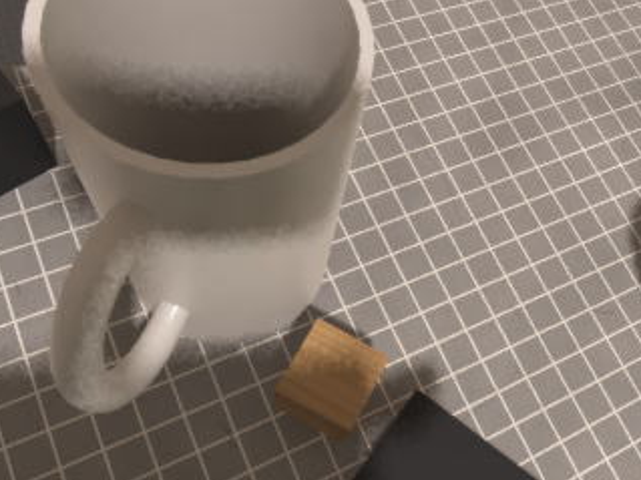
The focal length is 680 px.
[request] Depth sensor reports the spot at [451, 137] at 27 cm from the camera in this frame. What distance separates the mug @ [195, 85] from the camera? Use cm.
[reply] About 20 cm.
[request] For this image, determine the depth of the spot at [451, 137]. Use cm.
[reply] 27 cm.
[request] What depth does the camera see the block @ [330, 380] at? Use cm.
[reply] About 20 cm.
